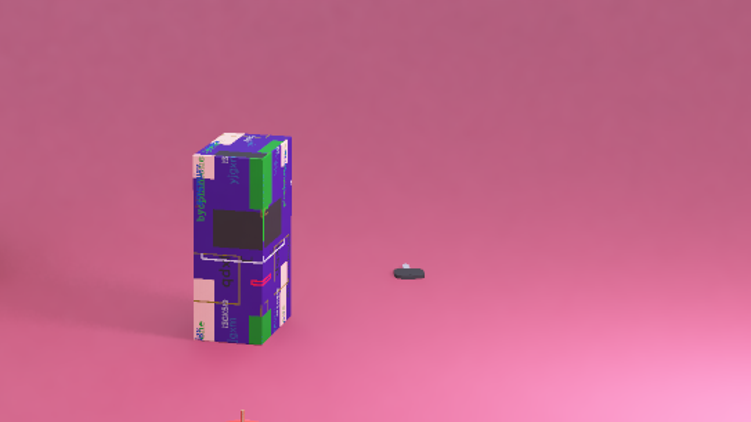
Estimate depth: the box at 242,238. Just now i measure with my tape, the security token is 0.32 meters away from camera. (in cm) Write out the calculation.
Actual span ≈ 17.6 cm
Edges: (242, 134), (242, 343)
Apparent span = 343 - 134 = 209 px
Focal length ≈ 2910 px
Distance from the camera = focal length * actual span / apparent span = 2910 * 17.6 / 209 = 245.1 cm
